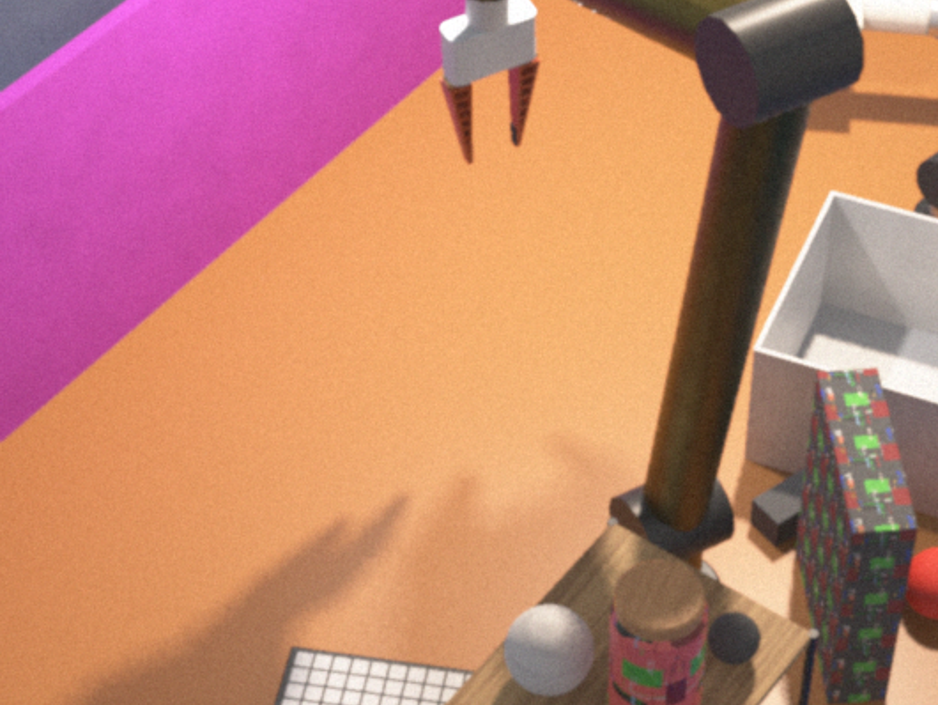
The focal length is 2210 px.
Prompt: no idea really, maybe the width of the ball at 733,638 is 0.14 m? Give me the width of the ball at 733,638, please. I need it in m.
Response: about 0.04 m

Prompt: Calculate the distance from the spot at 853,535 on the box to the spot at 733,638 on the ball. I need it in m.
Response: about 0.37 m

